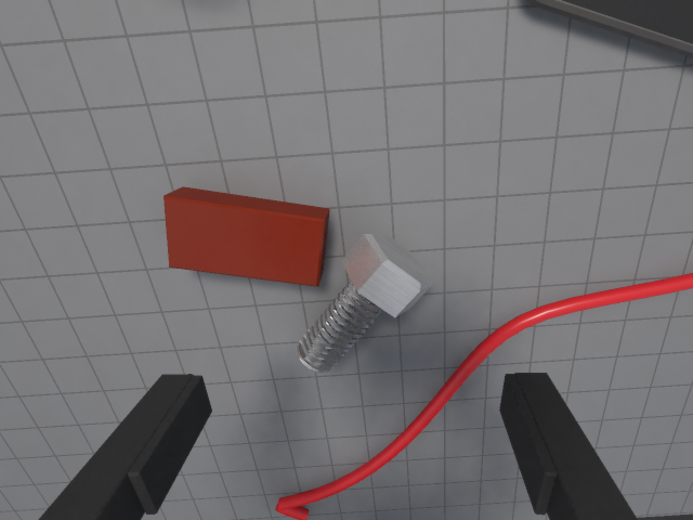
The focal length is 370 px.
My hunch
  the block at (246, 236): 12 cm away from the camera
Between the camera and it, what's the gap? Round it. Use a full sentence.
The block at (246, 236) is at a depth of 15 cm.

